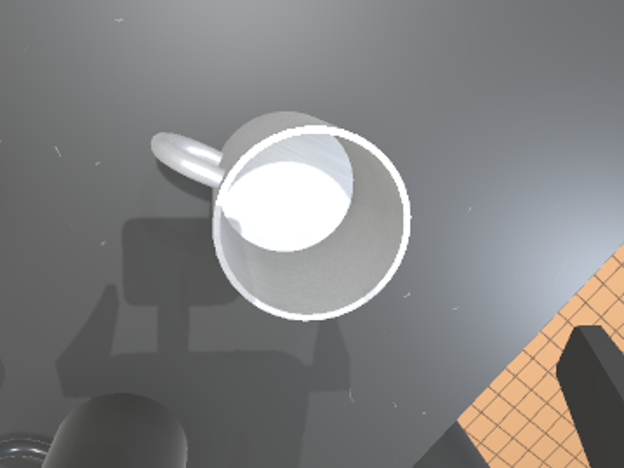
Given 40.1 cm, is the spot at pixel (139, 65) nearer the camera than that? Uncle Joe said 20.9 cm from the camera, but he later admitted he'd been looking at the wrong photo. yep
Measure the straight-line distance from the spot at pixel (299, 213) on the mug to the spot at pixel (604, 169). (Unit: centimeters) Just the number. 20.9
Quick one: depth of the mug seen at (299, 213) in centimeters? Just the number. 37.2
